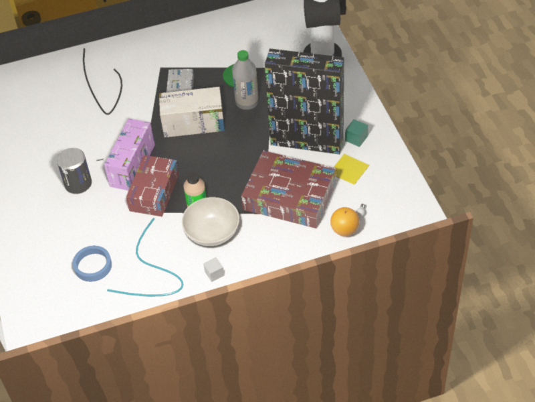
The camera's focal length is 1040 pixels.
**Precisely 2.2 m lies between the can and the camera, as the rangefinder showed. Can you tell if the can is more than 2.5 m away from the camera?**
no

